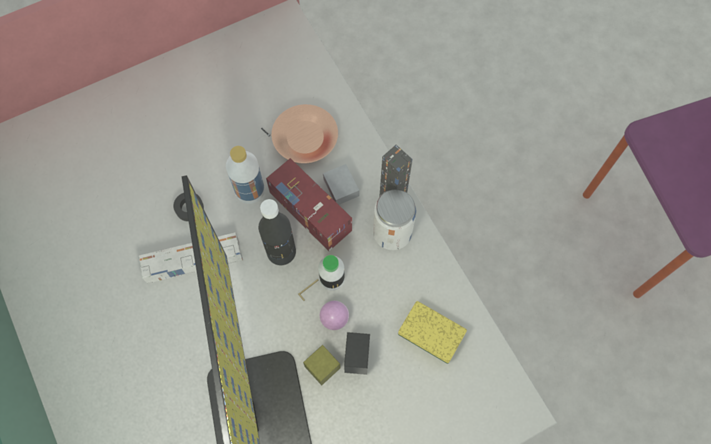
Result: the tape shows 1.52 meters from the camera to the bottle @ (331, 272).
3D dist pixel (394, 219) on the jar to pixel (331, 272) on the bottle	0.17 meters.
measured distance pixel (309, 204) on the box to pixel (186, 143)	0.36 meters.
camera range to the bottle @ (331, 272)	1.52 meters.
